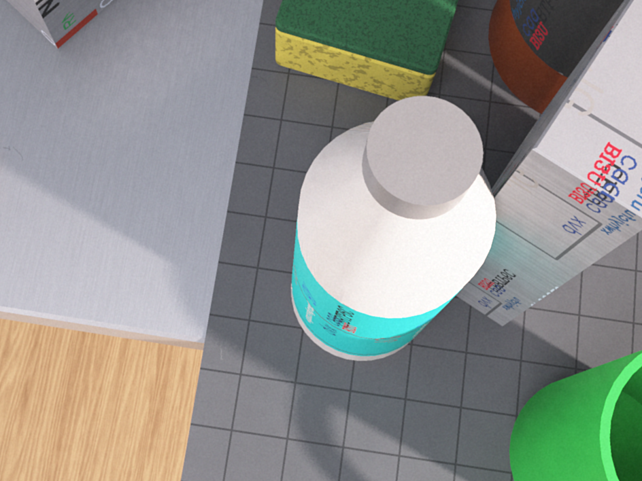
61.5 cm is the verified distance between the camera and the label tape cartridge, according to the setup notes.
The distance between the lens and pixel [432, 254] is 26.4 cm.
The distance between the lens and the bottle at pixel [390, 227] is 25.5 cm.
